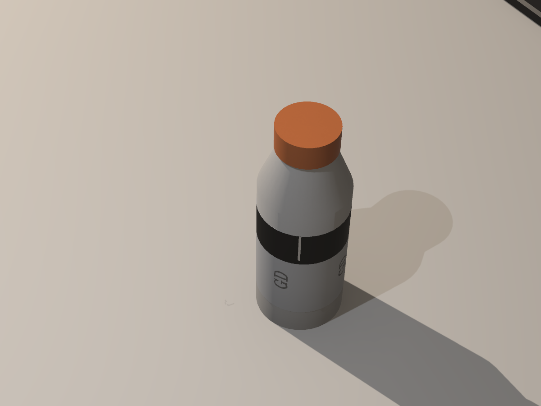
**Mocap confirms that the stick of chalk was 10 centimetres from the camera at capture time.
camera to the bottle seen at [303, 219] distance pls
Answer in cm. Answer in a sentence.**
Measured from the camera, the bottle seen at [303, 219] is 46.8 cm away.

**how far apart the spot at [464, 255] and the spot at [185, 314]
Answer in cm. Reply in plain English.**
Straight-line distance, the spot at [464, 255] to the spot at [185, 314]: 15.5 cm.

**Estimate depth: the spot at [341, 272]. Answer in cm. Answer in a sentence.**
Along the camera's viewing axis, the spot at [341, 272] is 51.5 cm out.

